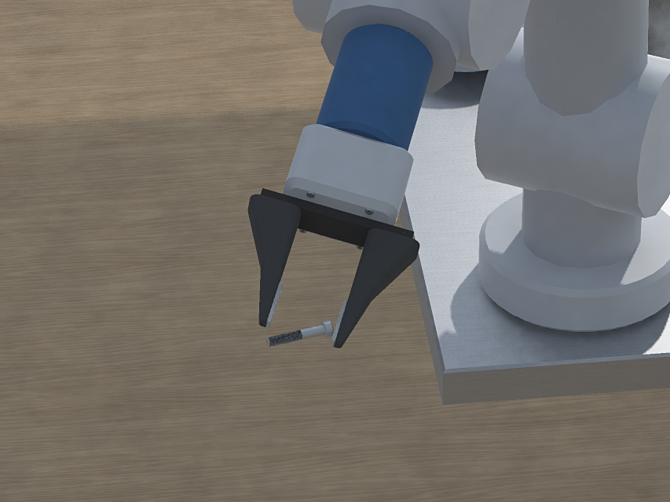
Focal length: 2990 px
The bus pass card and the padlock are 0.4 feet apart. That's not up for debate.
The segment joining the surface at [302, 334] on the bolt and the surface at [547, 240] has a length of 1.4 feet.
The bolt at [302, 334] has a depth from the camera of 5.4 feet.
